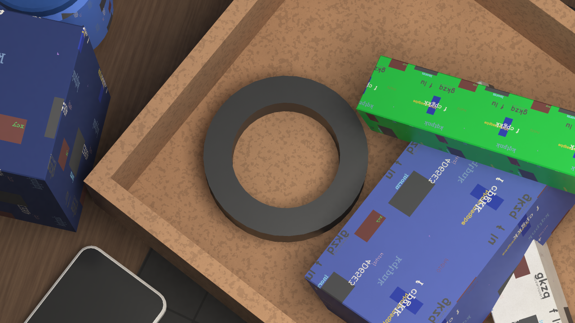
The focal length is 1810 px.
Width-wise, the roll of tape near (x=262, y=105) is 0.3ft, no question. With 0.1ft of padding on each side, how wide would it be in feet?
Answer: 0.5ft
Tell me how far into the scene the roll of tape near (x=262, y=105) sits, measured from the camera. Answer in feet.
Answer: approximately 3.3ft
